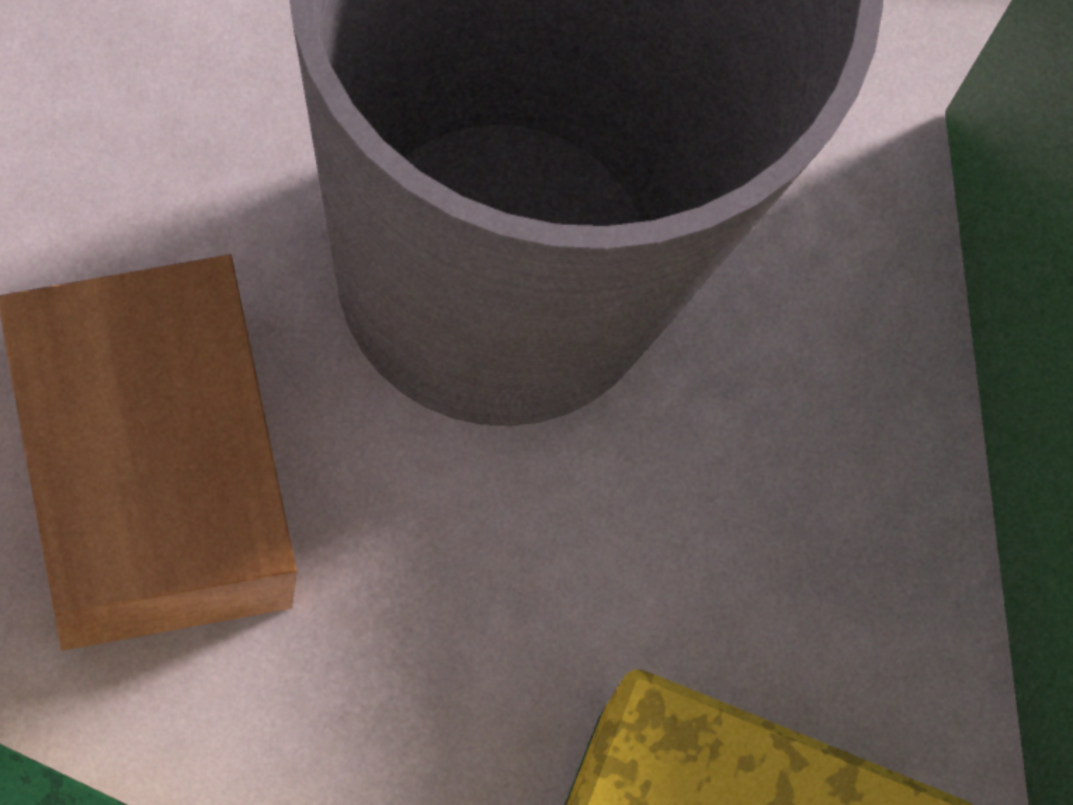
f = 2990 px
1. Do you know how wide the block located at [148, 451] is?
3.8 cm
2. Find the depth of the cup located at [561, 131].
50.1 cm
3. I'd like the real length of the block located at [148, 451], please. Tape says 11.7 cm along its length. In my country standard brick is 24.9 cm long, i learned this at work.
11.7 cm
